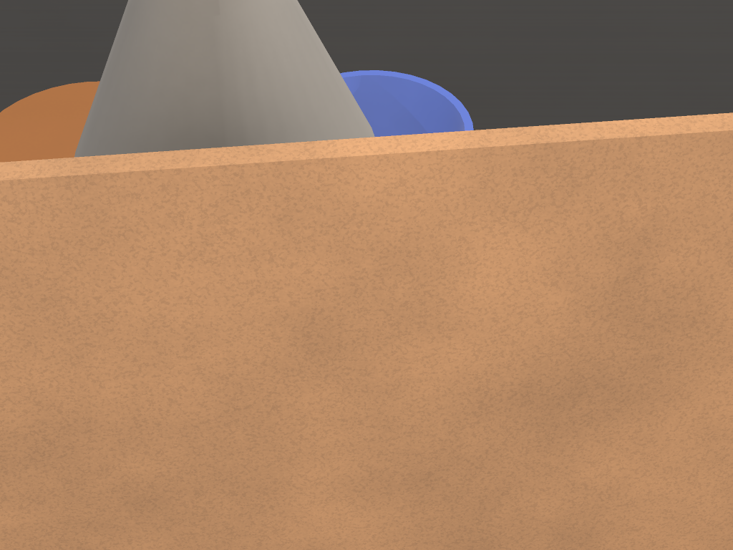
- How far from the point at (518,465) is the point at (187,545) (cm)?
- Approximately 9.3 centimeters.
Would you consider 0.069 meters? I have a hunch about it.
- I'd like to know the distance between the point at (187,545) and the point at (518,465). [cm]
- Approximately 9.3 centimeters.
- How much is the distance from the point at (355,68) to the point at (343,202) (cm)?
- Approximately 60.8 centimeters.
